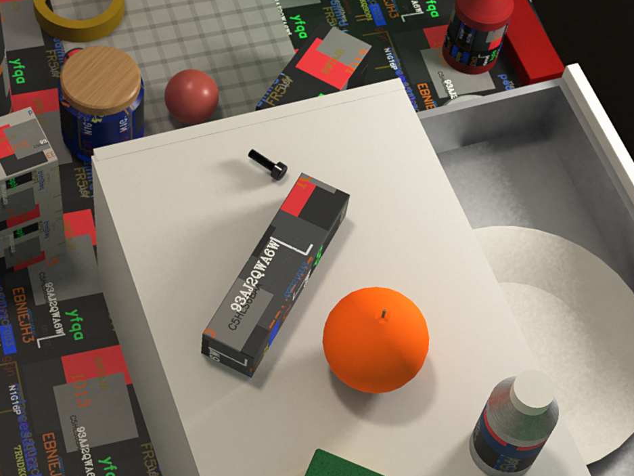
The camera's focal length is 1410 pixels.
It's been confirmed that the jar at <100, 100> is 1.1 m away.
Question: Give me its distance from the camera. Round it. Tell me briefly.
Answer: That's 1.1 m.

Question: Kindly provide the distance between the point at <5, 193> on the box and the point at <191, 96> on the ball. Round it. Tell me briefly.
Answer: Straight line: 0.21 m.

